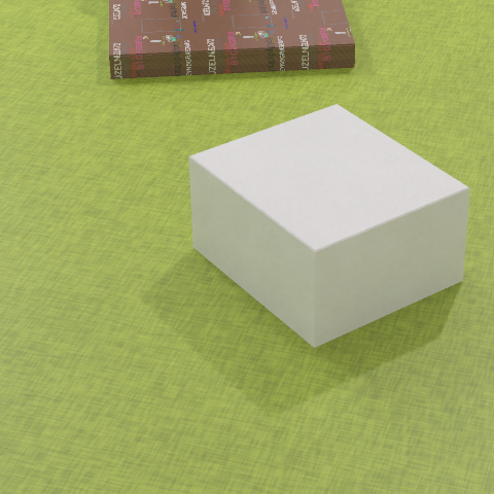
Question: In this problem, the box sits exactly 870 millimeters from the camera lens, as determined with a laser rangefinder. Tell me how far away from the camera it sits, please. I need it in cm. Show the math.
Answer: Distance = 87.0 cm (as stated)
Answer: 87.0 cm
